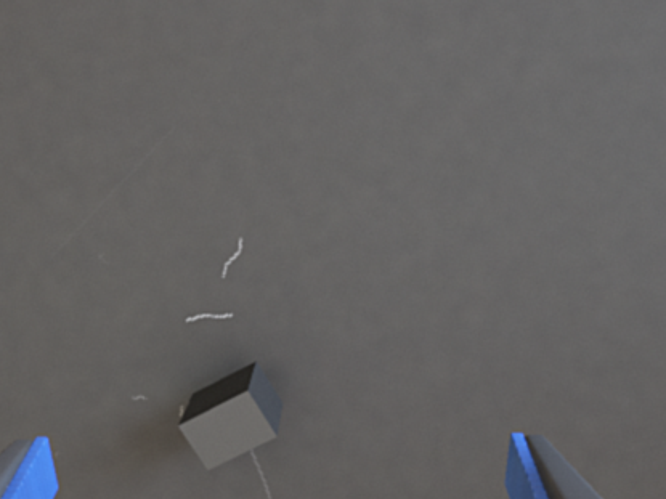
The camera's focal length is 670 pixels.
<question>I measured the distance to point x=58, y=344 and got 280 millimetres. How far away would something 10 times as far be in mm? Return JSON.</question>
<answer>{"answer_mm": 2800}</answer>
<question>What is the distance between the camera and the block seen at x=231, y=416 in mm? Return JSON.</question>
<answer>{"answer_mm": 259}</answer>
